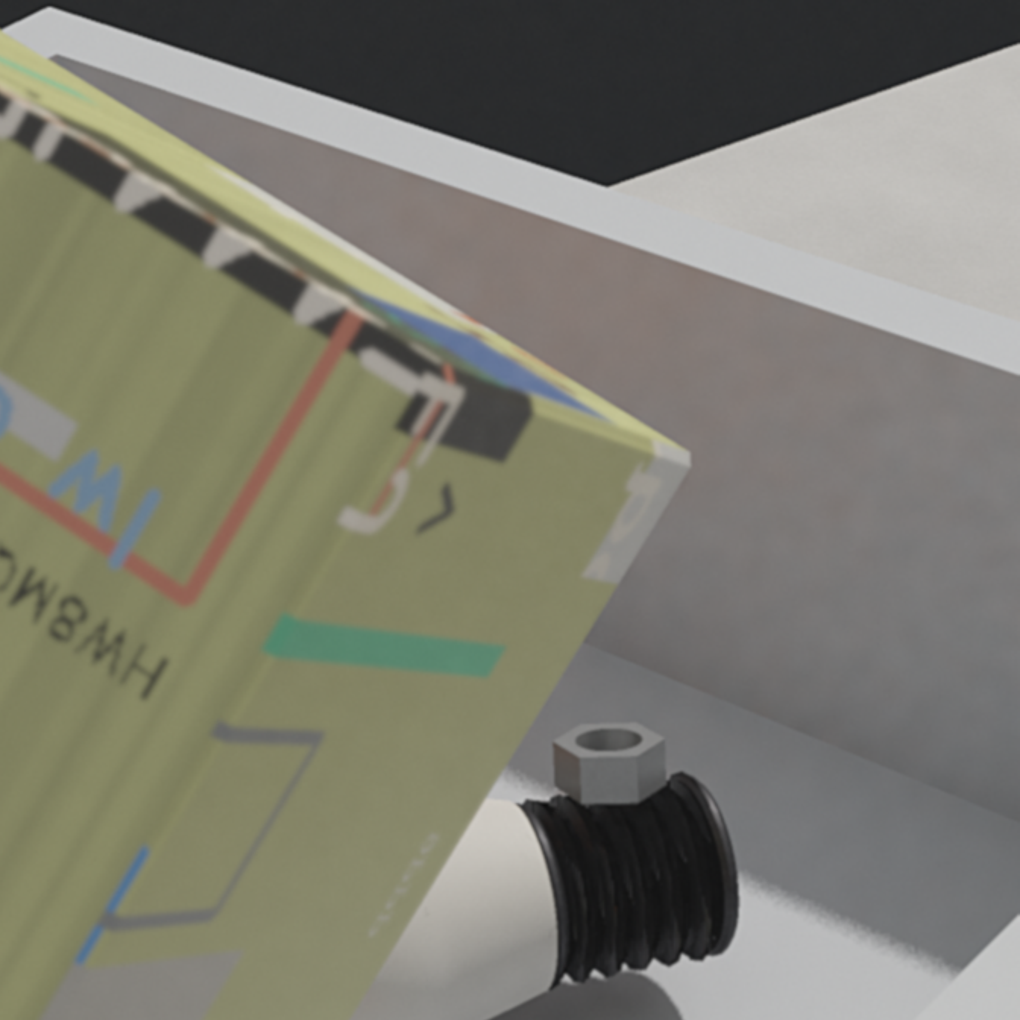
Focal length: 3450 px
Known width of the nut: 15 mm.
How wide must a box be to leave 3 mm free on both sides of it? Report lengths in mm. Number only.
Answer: 21
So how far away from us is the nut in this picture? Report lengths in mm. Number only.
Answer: 468
